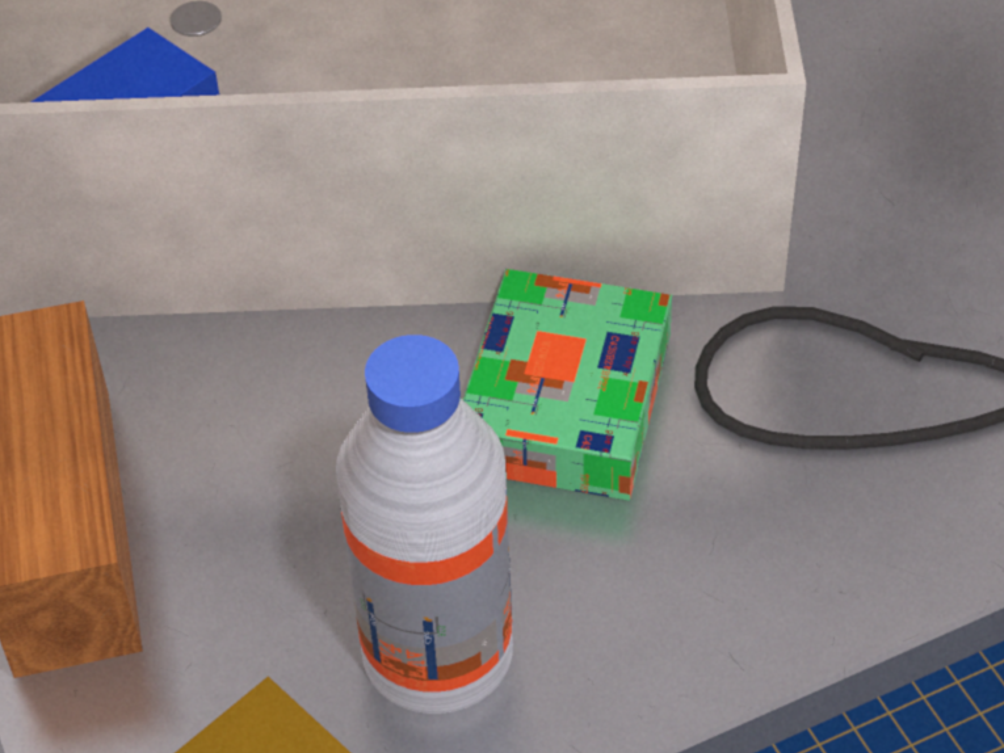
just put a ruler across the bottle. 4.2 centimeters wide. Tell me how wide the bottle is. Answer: 4.2 centimeters
